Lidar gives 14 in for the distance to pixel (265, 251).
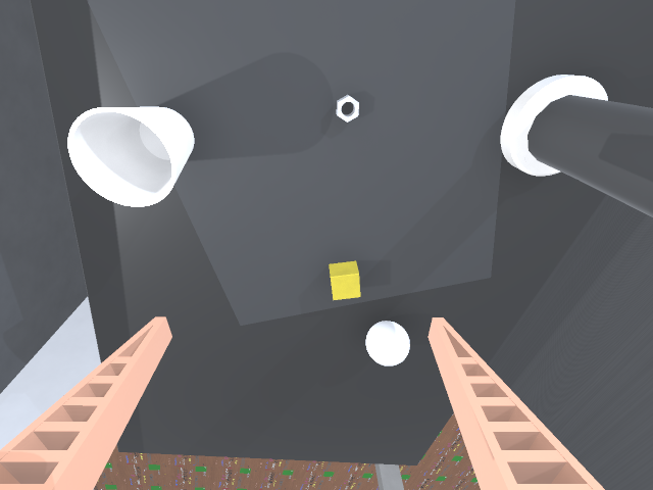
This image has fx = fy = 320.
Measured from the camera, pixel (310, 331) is 17 in away.
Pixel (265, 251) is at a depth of 14 in.
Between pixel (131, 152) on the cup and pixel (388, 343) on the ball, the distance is 13 in.
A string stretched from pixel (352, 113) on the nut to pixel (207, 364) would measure 15 in.
